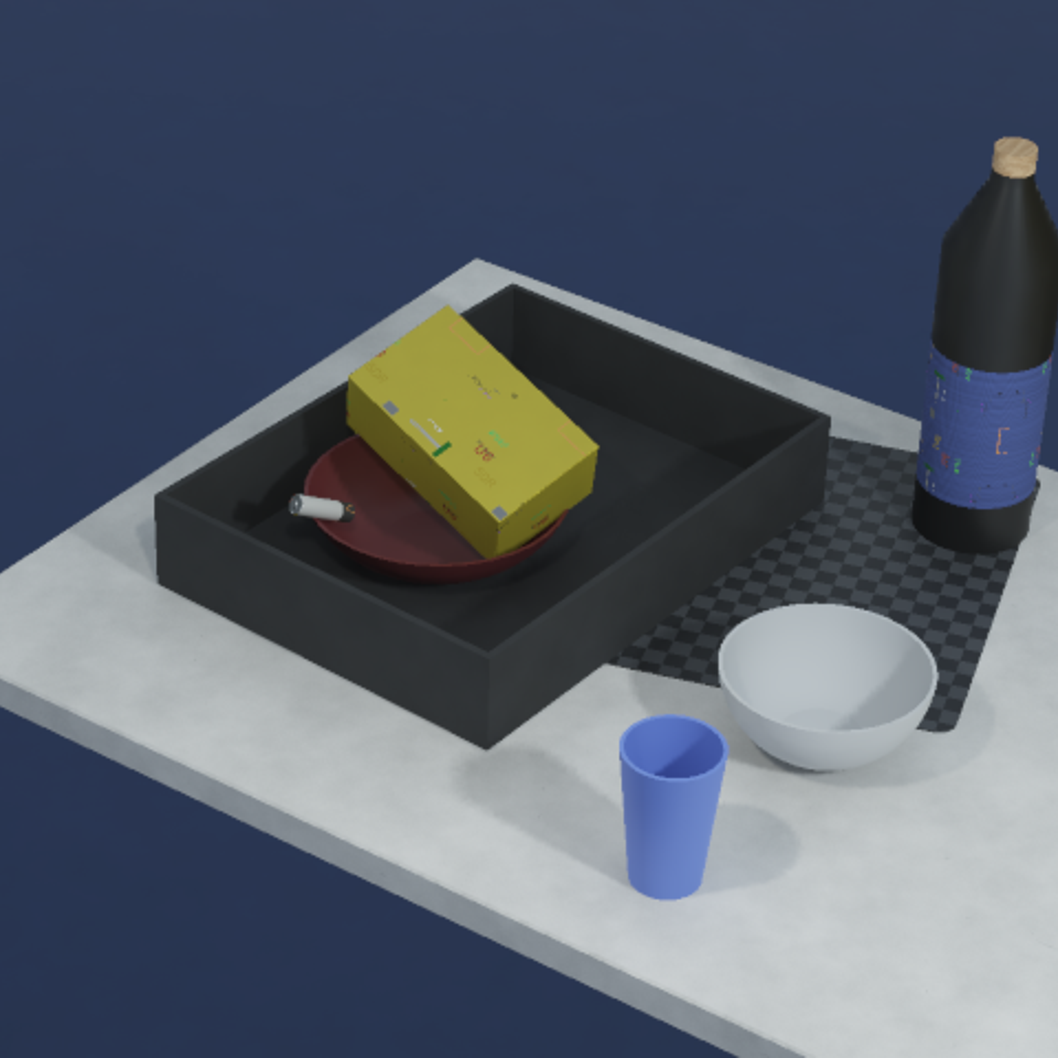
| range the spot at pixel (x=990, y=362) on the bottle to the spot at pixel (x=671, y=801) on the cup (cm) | 48 |
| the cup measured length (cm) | 12 |
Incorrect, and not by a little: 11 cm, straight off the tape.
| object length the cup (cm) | 11 |
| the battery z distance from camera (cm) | 221 |
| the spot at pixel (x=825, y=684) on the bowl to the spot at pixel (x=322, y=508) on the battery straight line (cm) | 36 |
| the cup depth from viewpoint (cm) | 193 |
